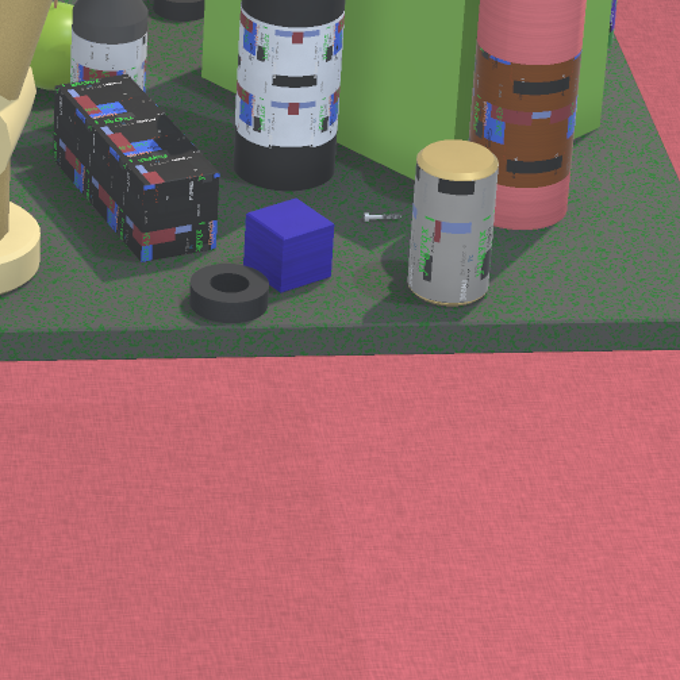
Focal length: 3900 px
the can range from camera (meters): 3.12
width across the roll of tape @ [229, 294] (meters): 0.06
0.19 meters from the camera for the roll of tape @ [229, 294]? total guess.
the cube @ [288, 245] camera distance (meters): 3.15
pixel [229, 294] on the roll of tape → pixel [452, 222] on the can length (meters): 0.19
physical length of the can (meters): 0.13
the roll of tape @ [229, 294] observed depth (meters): 3.12
